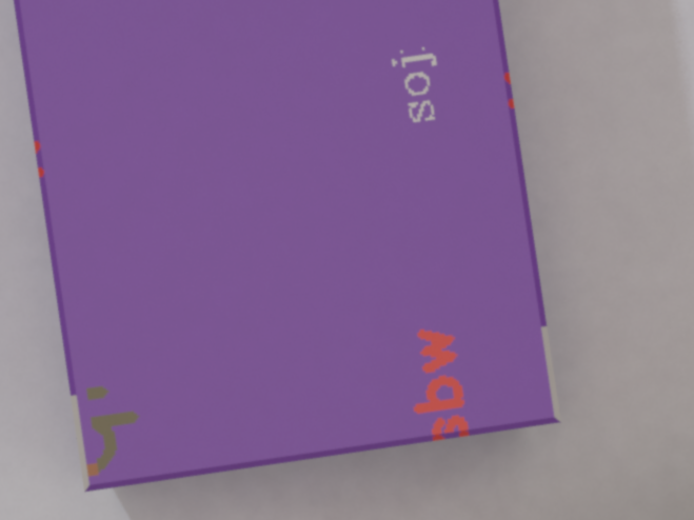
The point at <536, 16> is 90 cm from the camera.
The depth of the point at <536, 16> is 90 cm.
